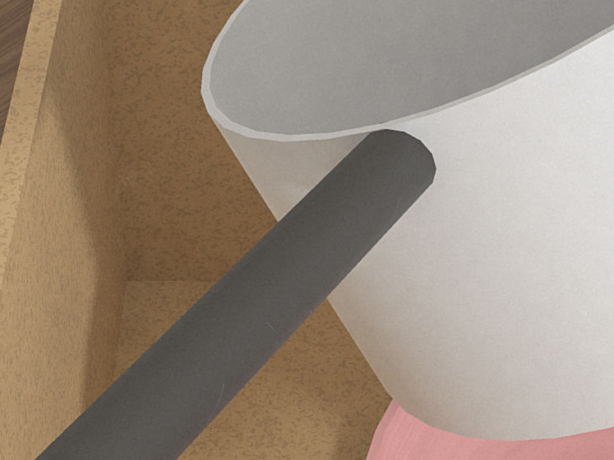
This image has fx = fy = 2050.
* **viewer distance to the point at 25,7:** 1133 millimeters
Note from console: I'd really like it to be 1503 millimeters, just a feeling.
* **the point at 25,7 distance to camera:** 1133 millimeters
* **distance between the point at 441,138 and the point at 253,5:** 155 millimeters
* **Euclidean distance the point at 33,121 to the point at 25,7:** 461 millimeters
